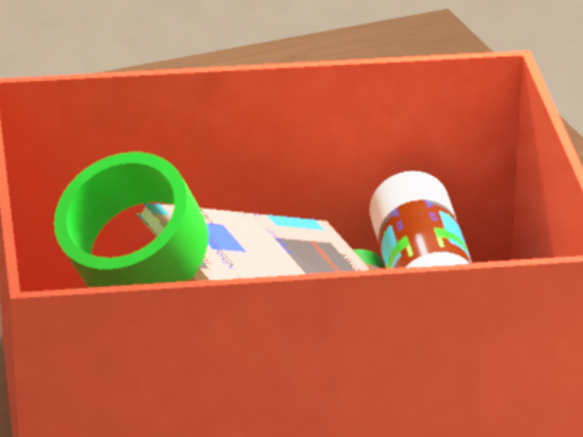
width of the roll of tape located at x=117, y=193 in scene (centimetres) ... 10
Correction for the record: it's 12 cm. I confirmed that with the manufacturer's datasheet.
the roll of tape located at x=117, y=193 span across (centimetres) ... 12
